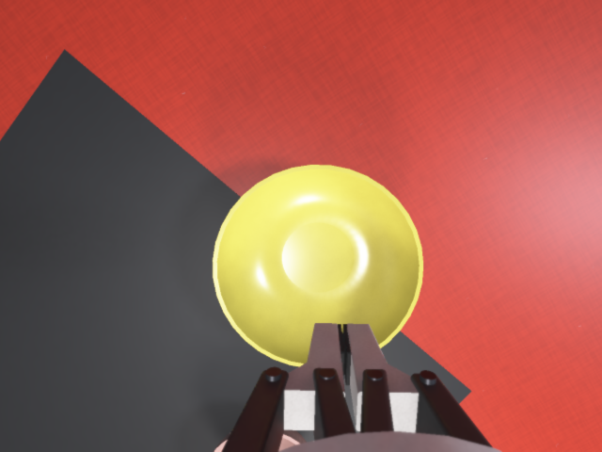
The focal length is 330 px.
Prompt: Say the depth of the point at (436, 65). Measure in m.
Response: ~0.251 metres

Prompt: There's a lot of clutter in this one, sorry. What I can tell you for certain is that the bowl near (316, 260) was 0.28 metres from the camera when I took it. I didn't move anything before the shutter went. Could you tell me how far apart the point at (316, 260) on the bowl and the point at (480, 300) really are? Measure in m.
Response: ~0.15 metres

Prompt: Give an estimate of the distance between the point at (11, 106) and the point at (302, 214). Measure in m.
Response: ~0.245 metres

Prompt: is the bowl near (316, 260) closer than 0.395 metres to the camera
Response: yes

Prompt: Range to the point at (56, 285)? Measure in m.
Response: ~0.299 metres

